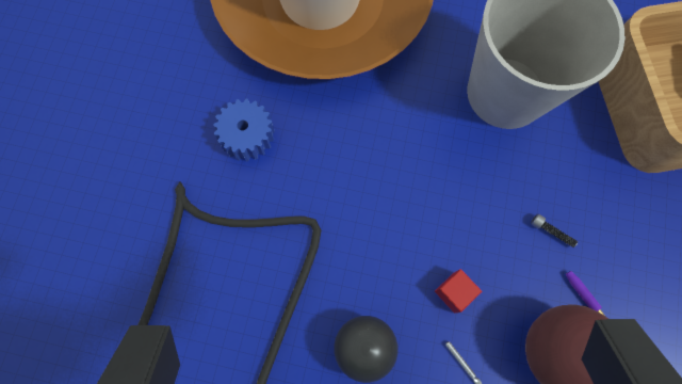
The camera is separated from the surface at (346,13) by 38 centimetres.
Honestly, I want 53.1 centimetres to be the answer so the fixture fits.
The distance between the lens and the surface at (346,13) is 38 centimetres.
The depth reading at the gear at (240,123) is 35.8 centimetres.
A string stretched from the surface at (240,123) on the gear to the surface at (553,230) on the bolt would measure 23.1 centimetres.
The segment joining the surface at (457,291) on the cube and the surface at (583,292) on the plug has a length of 8.9 centimetres.
